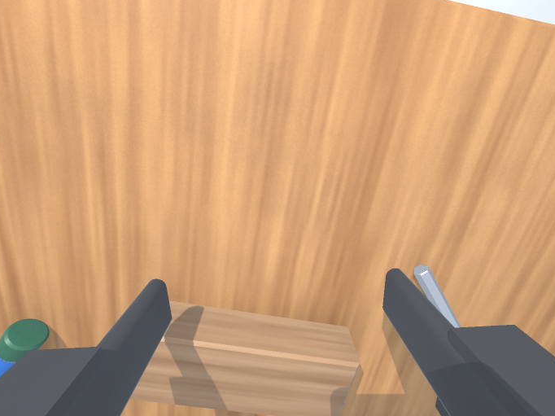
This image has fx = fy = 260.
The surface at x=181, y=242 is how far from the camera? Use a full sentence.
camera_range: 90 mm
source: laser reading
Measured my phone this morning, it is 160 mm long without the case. The surface at x=181, y=242 is at a depth of 90 mm.
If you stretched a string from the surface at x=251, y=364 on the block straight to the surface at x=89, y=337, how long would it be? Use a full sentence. The Euclidean distance from the surface at x=251, y=364 on the block to the surface at x=89, y=337 measures 67 mm.
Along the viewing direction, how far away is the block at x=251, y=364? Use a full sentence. Measured from the camera, the block at x=251, y=364 is 83 mm away.
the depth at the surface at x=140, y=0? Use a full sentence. The depth of the surface at x=140, y=0 is 69 mm.
